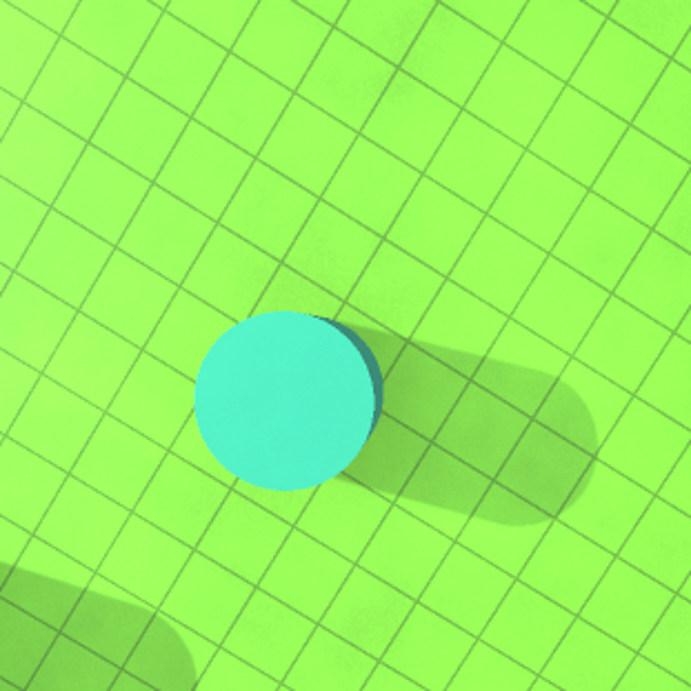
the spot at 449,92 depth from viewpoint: 26.1 cm
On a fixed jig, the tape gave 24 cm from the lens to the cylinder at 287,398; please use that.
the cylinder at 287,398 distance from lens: 24 cm
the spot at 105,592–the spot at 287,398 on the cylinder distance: 9.8 cm
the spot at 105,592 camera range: 28.9 cm
